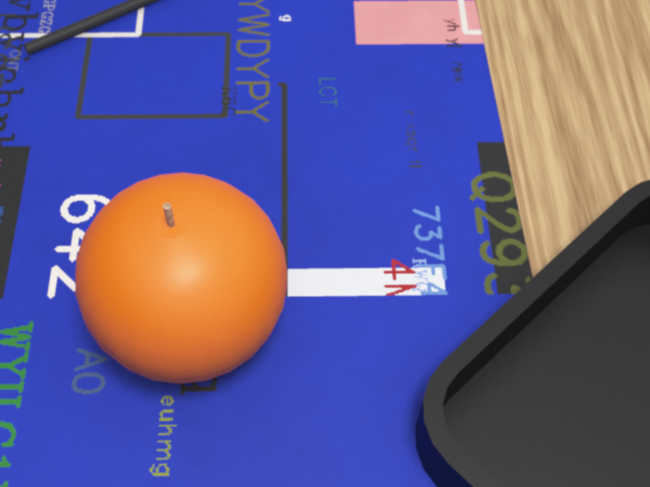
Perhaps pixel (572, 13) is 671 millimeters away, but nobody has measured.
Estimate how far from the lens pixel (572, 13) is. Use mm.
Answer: Pixel (572, 13) is at a depth of 437 millimeters.
